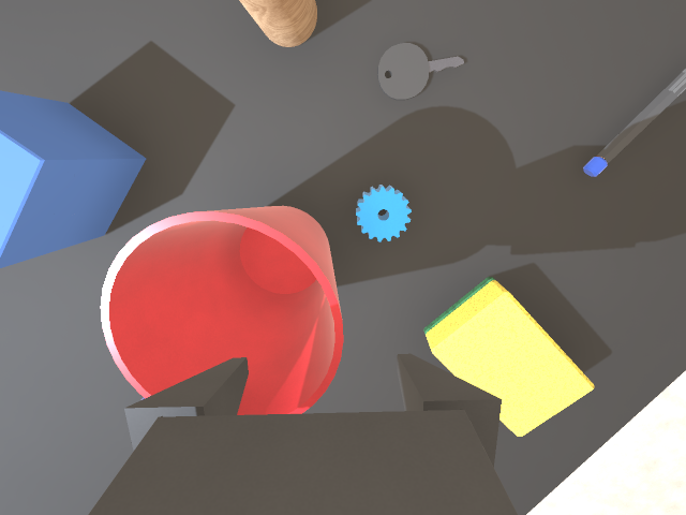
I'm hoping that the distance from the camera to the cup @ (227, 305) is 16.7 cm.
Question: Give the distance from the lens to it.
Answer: 19.6 cm

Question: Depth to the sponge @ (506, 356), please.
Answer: 20.9 cm

